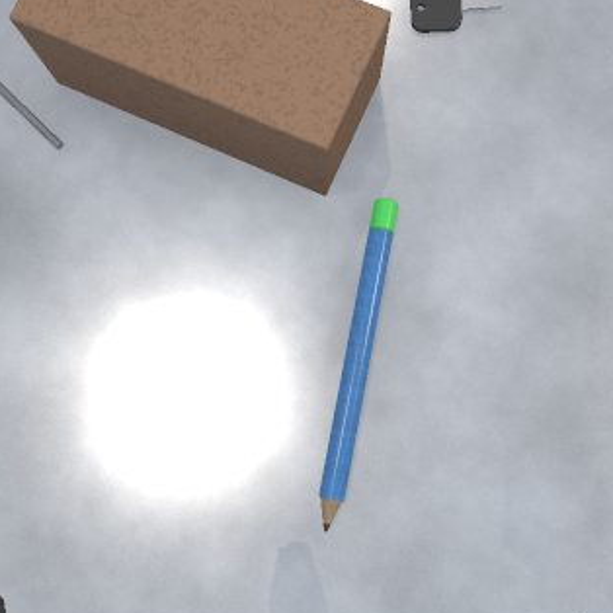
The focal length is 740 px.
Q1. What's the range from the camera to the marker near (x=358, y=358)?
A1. It's 31.7 cm away.

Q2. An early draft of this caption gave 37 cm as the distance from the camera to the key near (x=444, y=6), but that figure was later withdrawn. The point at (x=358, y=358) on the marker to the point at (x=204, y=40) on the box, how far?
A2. Straight line: 14.5 cm.

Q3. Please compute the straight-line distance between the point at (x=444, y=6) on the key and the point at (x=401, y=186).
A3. Just about 9 cm.

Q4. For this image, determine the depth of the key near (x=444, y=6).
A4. About 35.2 cm.

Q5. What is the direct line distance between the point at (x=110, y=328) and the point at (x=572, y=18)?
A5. That's roughly 26.1 cm.

